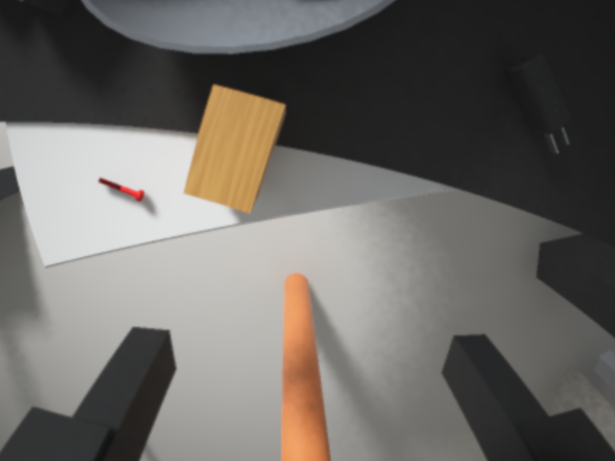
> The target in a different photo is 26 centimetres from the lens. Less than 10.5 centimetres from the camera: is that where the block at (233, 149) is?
No.
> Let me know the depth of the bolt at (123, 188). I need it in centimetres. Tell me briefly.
The depth of the bolt at (123, 188) is 18.3 centimetres.
